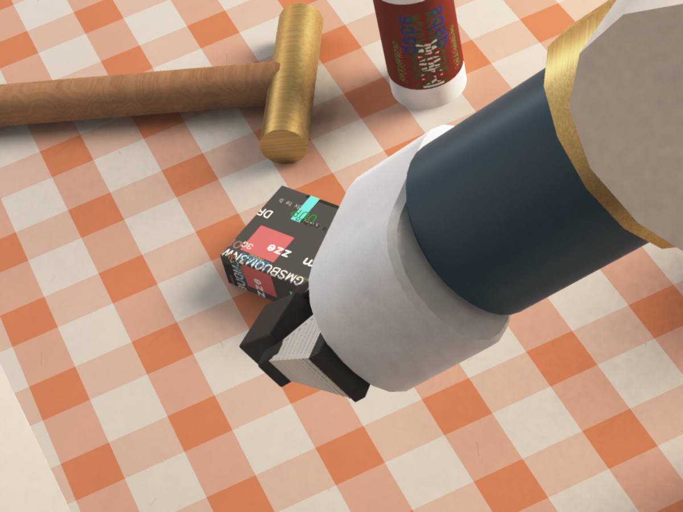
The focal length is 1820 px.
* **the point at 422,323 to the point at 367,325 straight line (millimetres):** 20
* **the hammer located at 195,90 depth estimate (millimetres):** 1053
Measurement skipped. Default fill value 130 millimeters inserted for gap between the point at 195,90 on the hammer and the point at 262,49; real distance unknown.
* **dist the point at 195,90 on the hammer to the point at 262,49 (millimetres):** 67
